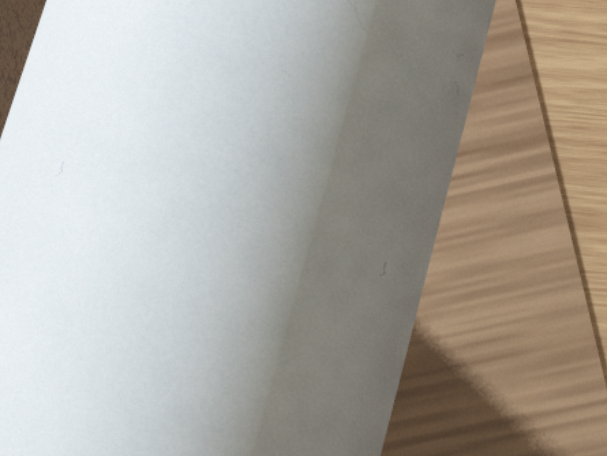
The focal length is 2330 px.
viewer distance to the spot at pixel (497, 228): 765 mm
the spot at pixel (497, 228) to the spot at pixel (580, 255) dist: 28 mm
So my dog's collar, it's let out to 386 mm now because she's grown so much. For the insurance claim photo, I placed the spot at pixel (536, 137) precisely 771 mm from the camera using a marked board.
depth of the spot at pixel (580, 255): 762 mm
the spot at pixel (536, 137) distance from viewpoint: 771 mm
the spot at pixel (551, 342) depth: 753 mm
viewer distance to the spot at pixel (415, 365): 757 mm
